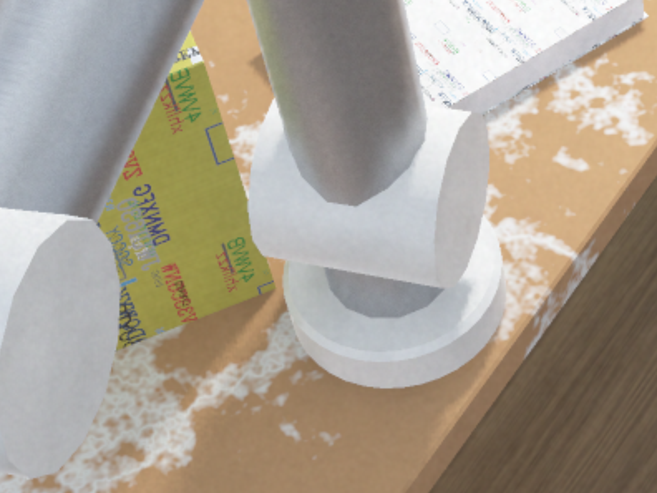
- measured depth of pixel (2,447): 28.1 inches
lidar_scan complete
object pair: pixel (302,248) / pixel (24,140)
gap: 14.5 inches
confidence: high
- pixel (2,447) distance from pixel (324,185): 15.1 inches
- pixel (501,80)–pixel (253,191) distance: 9.4 inches
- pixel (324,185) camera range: 42.1 inches
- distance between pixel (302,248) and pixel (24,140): 14.5 inches
